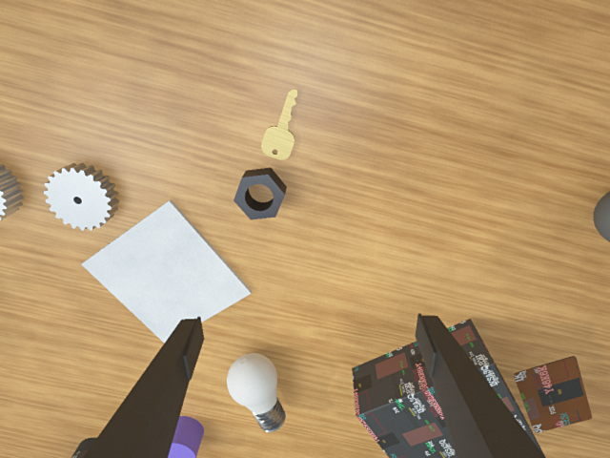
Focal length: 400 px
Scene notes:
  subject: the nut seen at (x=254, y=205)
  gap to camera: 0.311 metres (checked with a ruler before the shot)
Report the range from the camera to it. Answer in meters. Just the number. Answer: 0.311
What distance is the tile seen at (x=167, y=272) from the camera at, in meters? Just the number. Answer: 0.348
